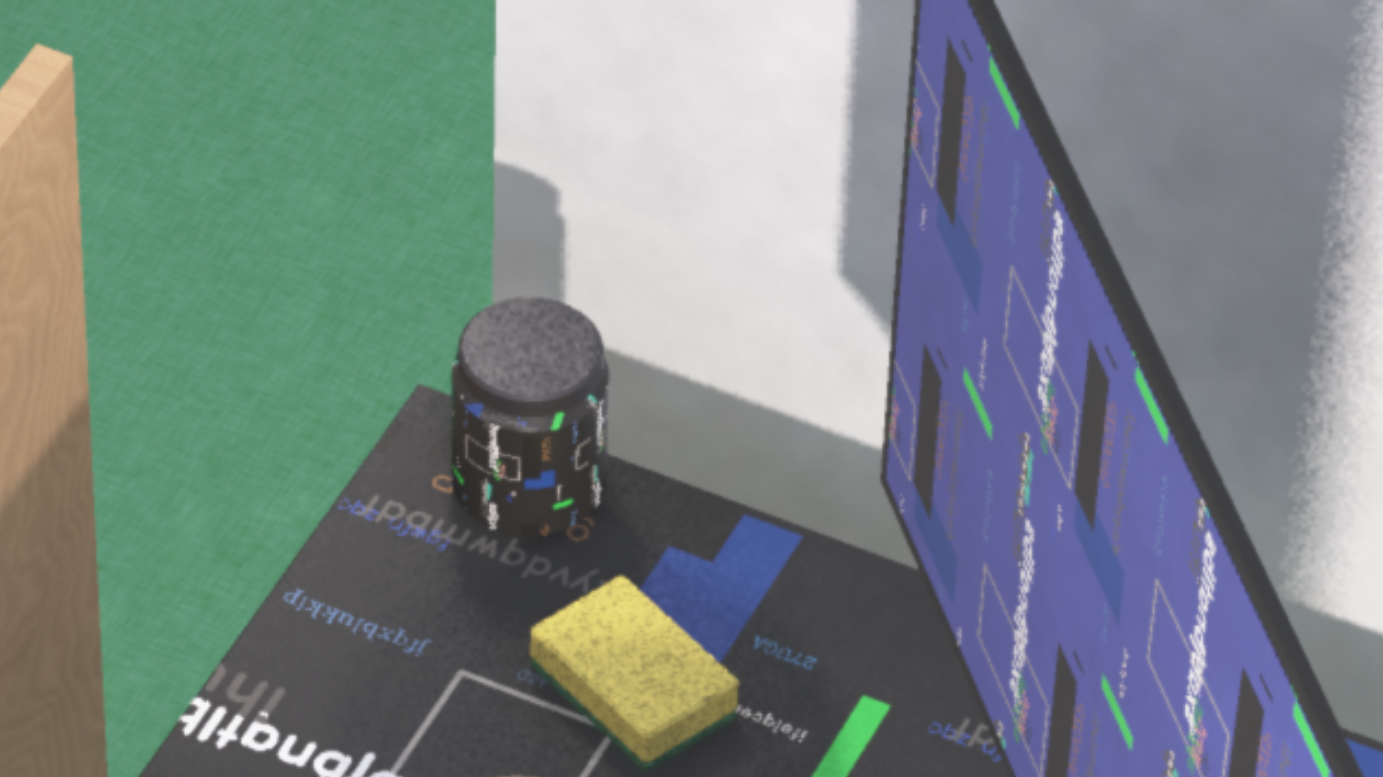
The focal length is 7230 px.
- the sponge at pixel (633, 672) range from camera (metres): 3.47
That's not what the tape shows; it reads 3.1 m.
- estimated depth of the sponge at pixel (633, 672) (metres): 3.1
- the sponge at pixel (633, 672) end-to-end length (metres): 0.08
